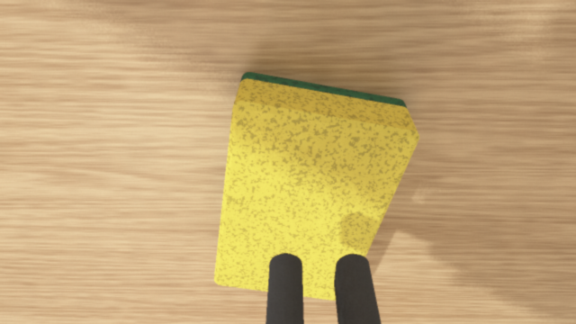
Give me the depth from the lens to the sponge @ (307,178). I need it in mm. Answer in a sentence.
I'd say 161 mm.

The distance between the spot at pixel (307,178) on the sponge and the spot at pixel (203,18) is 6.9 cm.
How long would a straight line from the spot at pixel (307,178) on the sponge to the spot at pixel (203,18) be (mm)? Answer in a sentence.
I get 69 mm.

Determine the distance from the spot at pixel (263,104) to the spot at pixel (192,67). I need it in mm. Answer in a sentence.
I get 39 mm.

